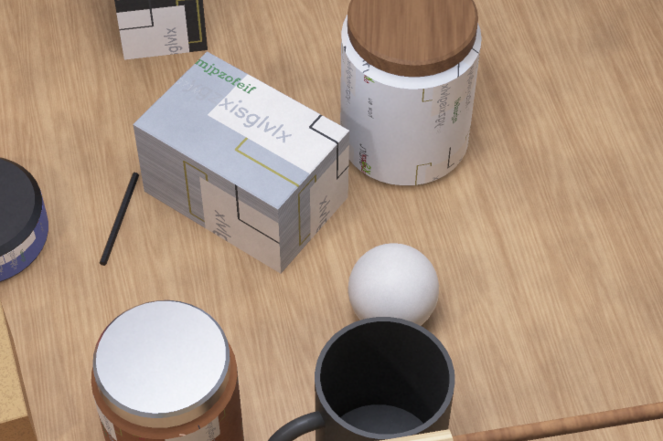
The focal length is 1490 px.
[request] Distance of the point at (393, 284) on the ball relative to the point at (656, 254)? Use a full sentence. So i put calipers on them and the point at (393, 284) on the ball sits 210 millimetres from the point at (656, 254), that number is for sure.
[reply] A straight line from the point at (393, 284) on the ball to the point at (656, 254) would be 210 millimetres long.
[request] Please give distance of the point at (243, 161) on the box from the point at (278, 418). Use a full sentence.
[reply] Measured in 3D, the distance from the point at (243, 161) on the box to the point at (278, 418) is 175 millimetres.
